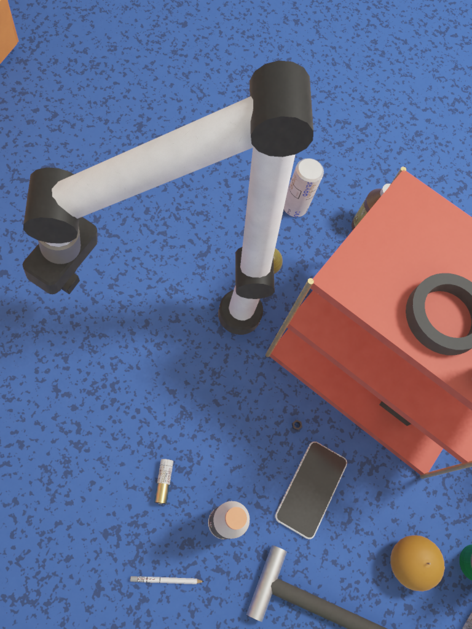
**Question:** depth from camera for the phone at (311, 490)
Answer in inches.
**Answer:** 39.7 inches

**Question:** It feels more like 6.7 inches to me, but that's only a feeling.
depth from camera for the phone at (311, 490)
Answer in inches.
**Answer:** 39.7 inches

